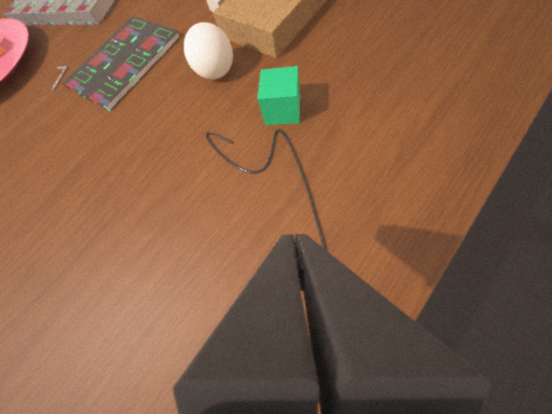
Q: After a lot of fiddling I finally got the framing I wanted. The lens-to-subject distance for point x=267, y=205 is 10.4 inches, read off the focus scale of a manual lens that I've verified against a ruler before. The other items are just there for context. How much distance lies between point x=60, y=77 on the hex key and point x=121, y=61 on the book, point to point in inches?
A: About 5.1 inches
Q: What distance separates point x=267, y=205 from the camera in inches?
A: 10.4 inches
